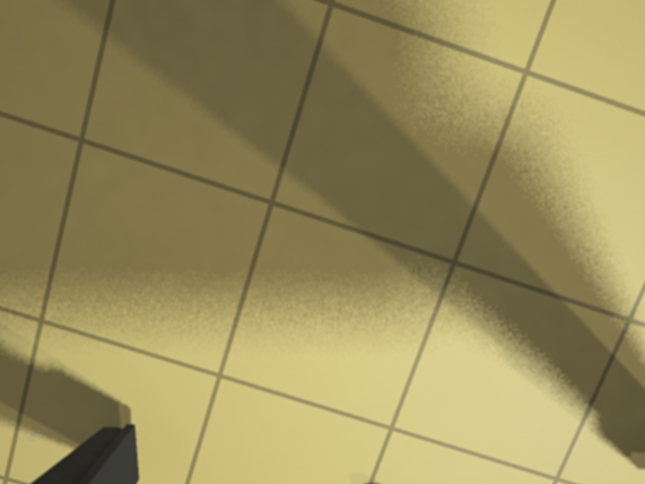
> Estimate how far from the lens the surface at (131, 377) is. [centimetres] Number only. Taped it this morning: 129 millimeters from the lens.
12.9
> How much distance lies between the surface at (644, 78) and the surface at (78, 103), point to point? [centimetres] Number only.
12.1
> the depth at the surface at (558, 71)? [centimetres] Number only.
11.3
